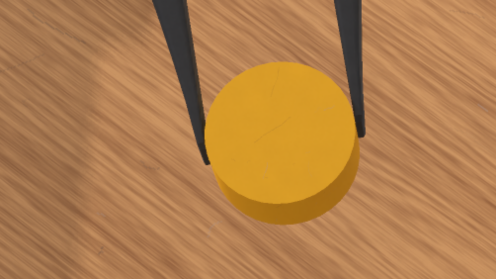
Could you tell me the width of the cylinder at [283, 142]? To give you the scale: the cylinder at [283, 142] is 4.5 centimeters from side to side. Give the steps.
Actual span ≈ 4.5 cm (given)
So the width is 4.5 cm.
